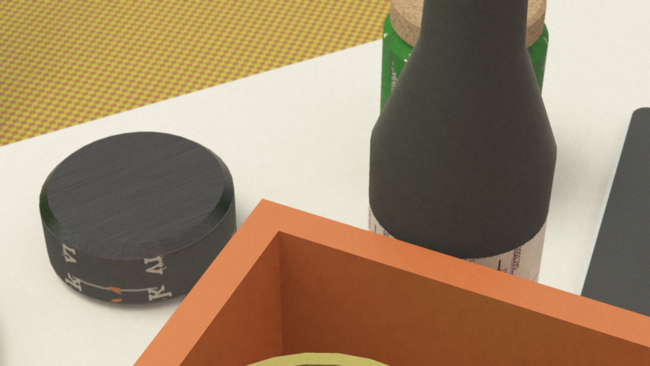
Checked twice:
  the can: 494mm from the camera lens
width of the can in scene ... 76mm.
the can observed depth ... 494mm.
